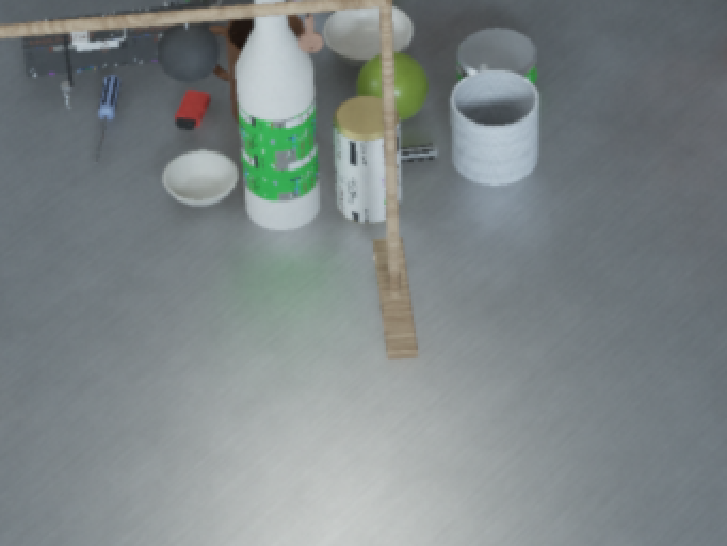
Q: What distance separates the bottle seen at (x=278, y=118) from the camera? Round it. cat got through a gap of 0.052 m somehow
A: The z-distance from the camera to the bottle seen at (x=278, y=118) is 2.9 m.
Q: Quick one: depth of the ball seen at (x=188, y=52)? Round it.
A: Seen from the camera, the ball seen at (x=188, y=52) lies at a depth of 2.7 m.
